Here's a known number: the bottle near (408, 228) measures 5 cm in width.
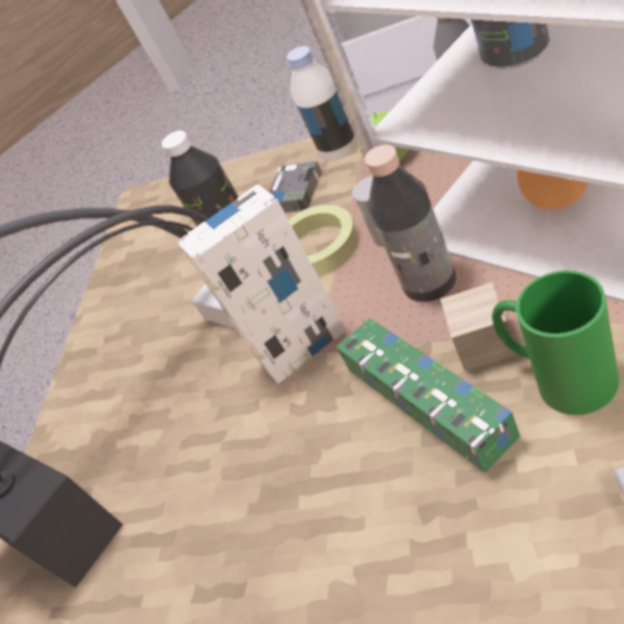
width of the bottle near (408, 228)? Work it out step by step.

Actual span ≈ 5.0 cm (your figure)
So the width is 5.0 cm.
